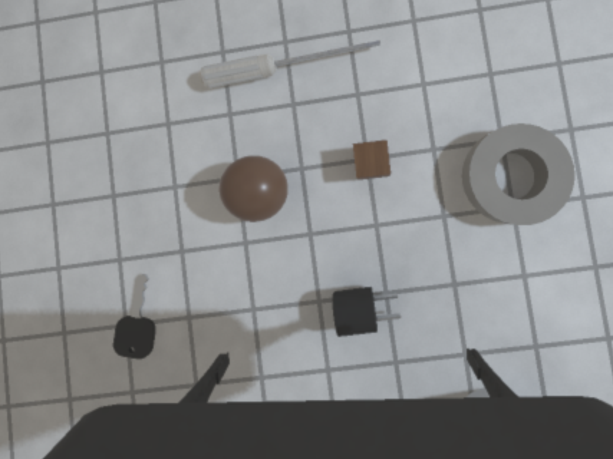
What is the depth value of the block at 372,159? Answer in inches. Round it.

9 inches

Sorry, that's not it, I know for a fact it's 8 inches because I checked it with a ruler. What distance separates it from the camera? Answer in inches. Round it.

8 inches

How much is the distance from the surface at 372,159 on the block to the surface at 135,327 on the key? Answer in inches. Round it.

7 inches

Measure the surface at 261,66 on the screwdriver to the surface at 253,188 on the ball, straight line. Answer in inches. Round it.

3 inches

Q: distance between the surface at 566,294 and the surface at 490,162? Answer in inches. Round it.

4 inches

